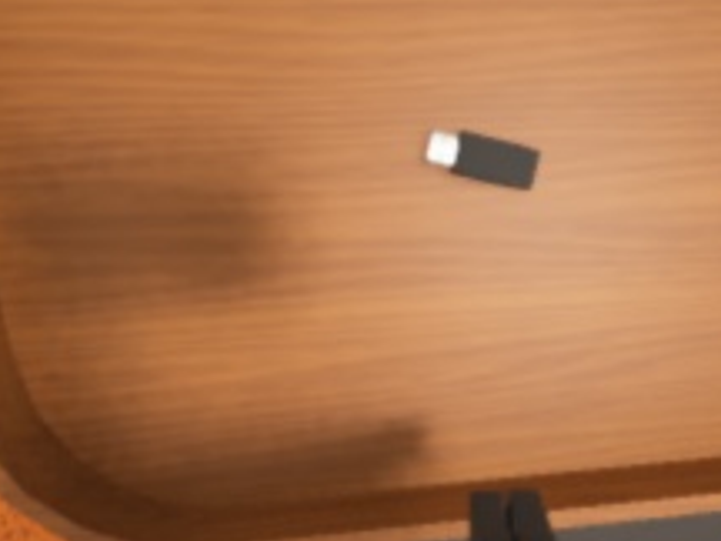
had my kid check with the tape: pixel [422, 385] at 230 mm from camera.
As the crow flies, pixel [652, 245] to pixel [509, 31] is 94 mm.
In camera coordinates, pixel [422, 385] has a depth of 230 mm.
